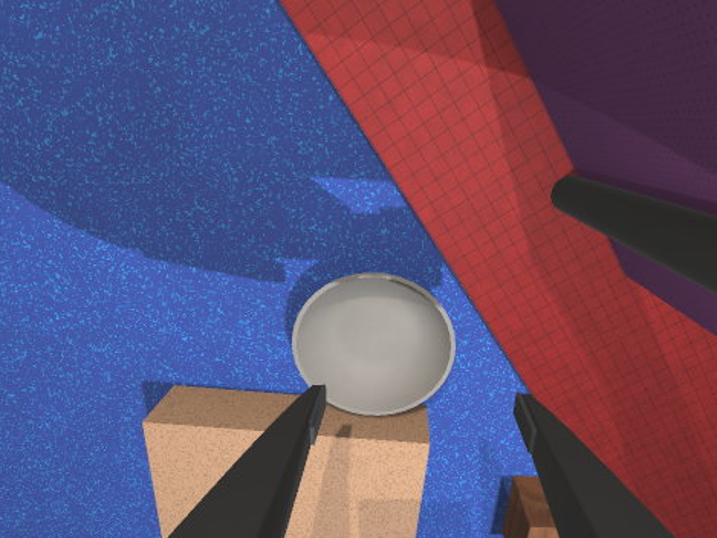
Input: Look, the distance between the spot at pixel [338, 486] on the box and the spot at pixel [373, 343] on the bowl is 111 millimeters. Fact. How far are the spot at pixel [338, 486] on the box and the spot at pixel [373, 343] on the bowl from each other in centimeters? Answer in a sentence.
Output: The direct distance between the spot at pixel [338, 486] on the box and the spot at pixel [373, 343] on the bowl works out to 11.1cm.
